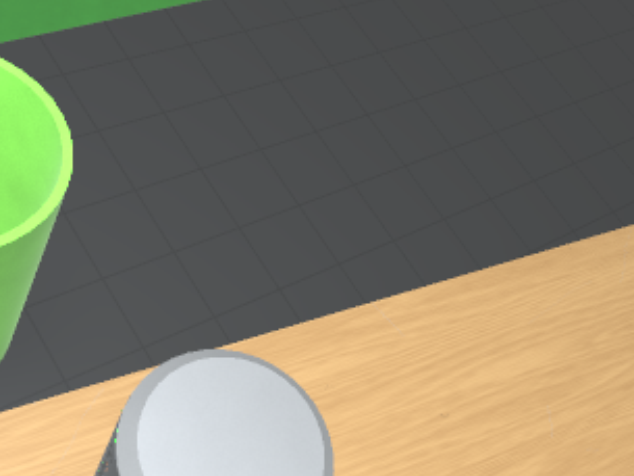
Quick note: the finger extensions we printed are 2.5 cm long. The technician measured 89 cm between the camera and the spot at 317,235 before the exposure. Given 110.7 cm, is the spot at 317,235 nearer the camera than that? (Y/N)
Y

